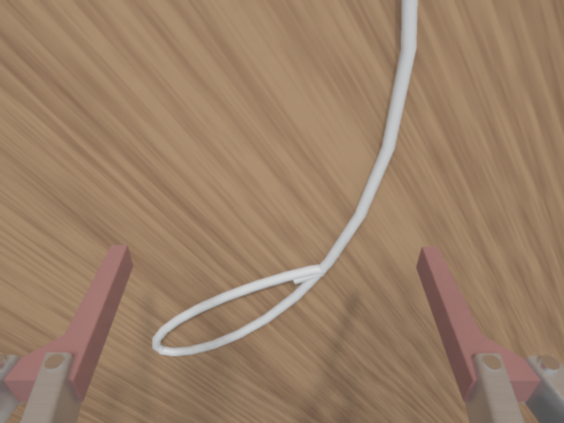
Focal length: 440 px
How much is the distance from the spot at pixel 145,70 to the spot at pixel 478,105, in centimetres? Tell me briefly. Looks like 12.6 centimetres.
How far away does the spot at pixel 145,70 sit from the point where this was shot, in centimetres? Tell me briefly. It's roughly 16.1 centimetres from the lens.
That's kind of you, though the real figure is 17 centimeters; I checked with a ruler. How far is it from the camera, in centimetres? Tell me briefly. It's 17 centimetres away.
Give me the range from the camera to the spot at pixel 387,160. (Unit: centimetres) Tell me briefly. 18.9 centimetres.
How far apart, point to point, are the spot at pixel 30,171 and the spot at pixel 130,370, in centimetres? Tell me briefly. I get 16.7 centimetres.
